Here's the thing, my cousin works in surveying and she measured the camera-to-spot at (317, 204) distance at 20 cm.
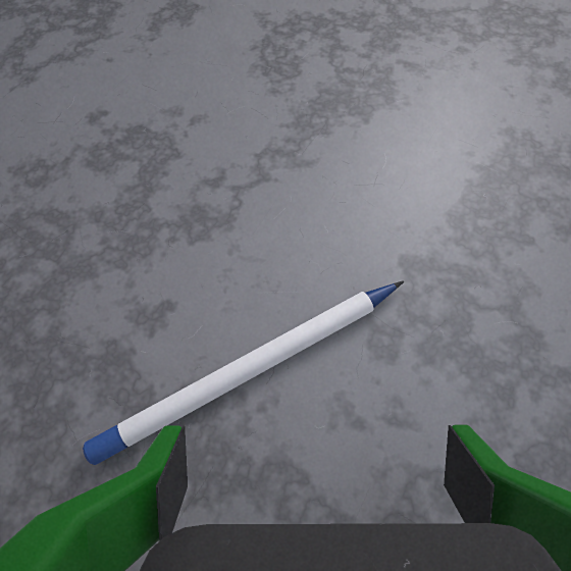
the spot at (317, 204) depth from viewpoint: 20 cm
